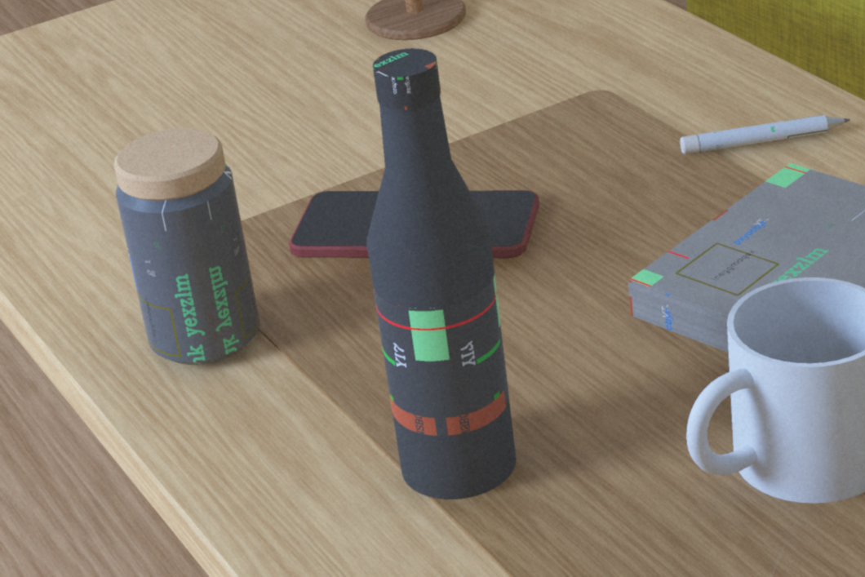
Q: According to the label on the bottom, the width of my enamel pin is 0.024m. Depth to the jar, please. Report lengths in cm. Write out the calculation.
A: Physical size ≈ 6.4 cm
Edge pixels: (130, 258), (242, 234)
Apparent size = √((242 - 130)² + (258 - 234)²) = 115 px
Focal length ≈ 2020 px
Distance from the camera = focal length · physical size / apparent size = 2020 · 6.4 / 115 = 112.4 cm
